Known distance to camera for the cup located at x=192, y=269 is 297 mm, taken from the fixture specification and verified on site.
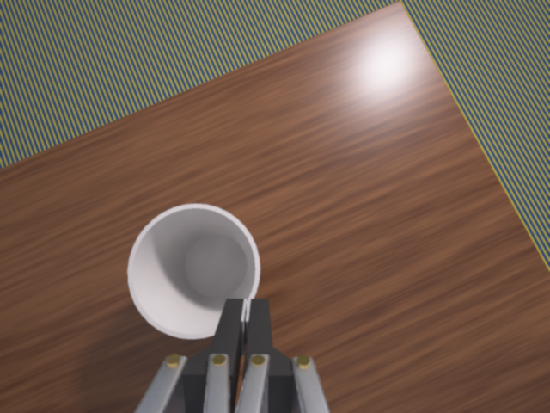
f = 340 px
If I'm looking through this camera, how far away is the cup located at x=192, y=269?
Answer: 297 mm
